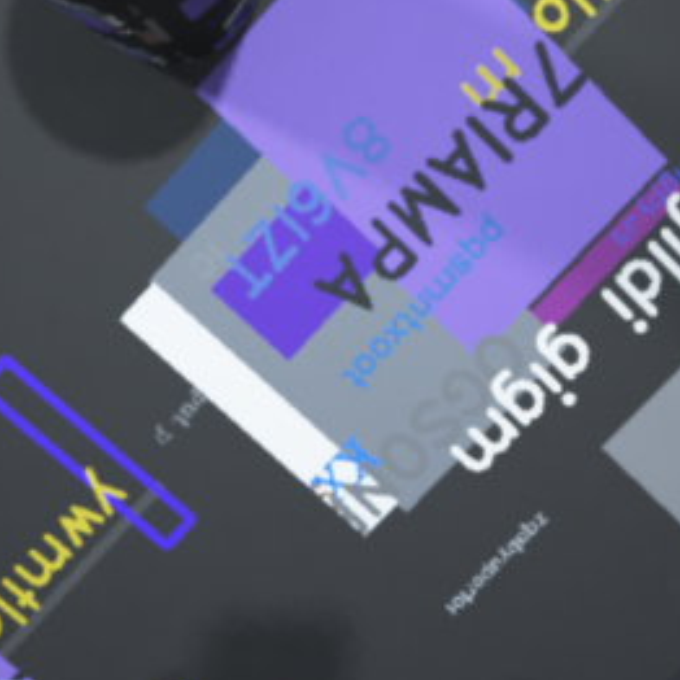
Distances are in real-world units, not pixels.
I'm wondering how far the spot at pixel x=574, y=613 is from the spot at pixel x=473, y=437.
around 8 centimeters
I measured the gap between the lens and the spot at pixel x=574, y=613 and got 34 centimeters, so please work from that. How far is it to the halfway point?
17 centimeters
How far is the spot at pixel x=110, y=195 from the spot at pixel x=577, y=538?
around 22 centimeters
